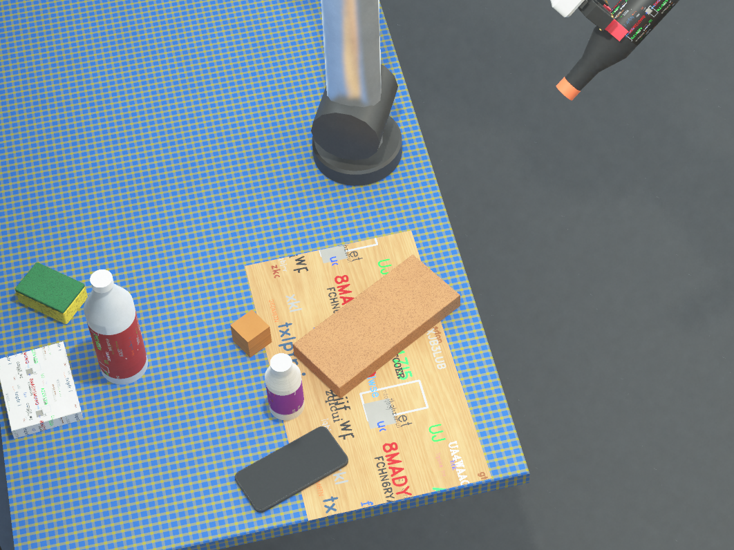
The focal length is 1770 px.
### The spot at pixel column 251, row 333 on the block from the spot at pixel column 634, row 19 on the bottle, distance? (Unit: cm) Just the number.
69

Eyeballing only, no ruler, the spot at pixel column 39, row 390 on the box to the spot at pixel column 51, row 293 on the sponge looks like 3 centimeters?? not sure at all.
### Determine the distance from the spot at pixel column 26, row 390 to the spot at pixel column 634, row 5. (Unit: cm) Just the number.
100

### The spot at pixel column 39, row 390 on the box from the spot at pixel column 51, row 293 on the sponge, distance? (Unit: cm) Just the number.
16

